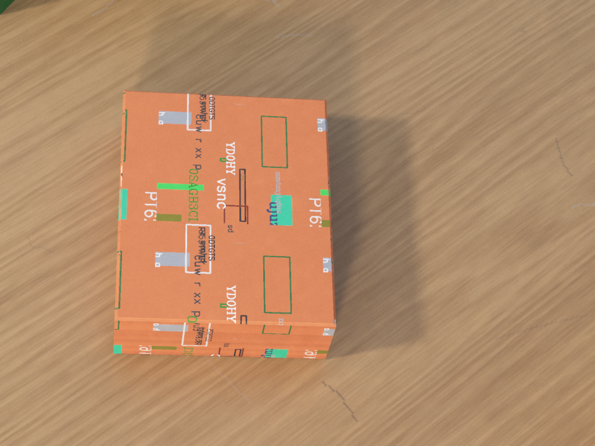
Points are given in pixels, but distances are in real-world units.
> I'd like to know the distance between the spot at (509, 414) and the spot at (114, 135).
Looks like 169 mm.
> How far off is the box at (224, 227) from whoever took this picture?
The depth is 478 mm.
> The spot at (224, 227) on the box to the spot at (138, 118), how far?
Close to 50 mm.
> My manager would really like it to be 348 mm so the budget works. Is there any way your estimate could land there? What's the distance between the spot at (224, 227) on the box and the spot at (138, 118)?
~50 mm
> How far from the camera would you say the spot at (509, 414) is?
It's 487 mm away.
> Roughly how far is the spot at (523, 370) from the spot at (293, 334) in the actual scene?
They're about 83 mm apart.
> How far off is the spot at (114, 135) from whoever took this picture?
Somewhere near 522 mm.
